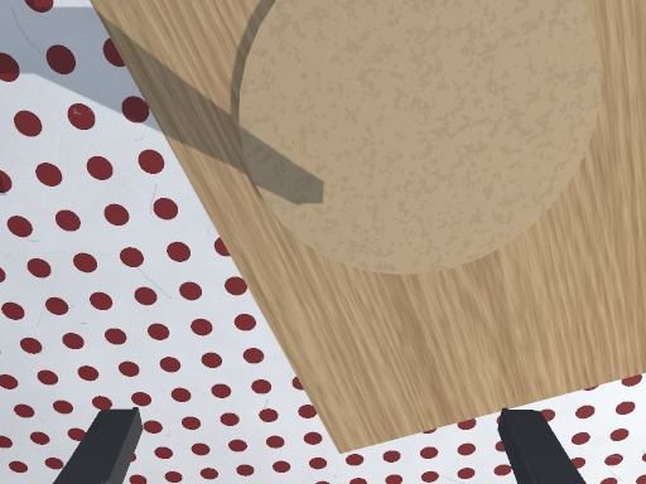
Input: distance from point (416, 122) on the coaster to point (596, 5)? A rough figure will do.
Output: 6 cm
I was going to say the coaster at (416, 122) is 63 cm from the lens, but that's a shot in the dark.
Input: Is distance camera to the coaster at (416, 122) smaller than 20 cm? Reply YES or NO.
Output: YES
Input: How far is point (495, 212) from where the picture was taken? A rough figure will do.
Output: 17 cm
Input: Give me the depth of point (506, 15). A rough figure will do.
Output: 14 cm
